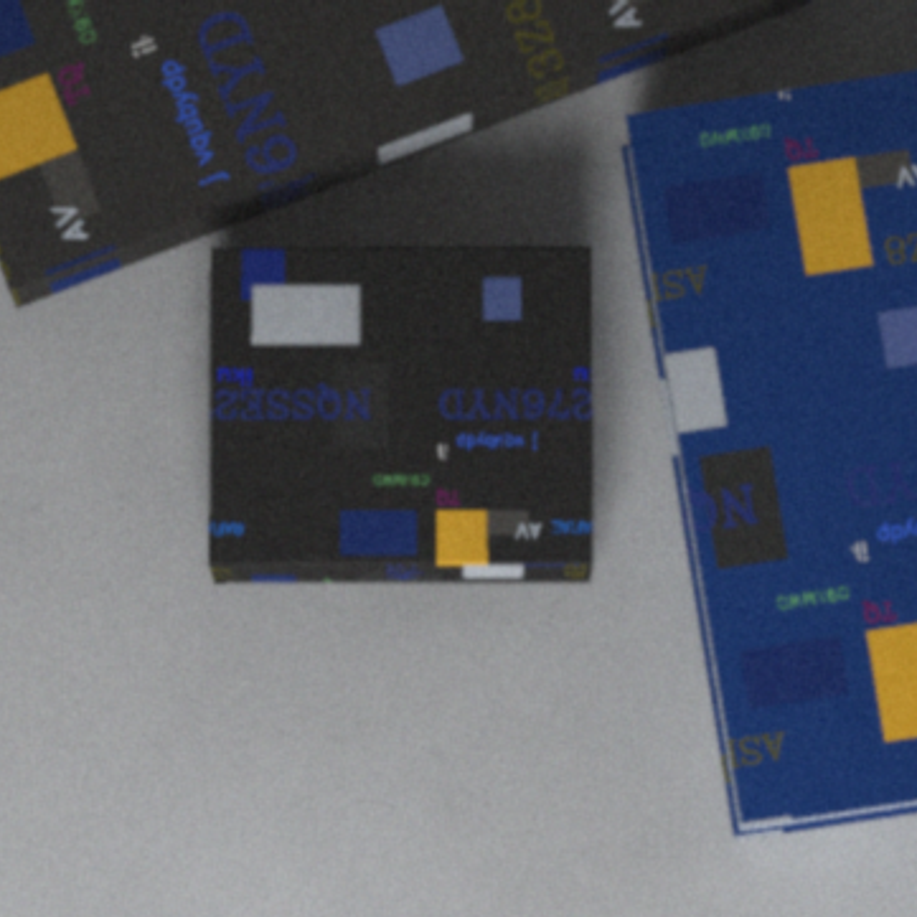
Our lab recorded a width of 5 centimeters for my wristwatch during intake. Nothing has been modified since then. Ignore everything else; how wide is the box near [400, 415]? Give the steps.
Depth ≈ 117.8 cm
Opposite edges: (209, 415), (590, 415)
Size in pixels = 590 - 209 = 381 px
Focal length ≈ 5030 px
True size = depth * size in pixels / focal length = 117.8 * 381 / 5030 = 8.9 cm
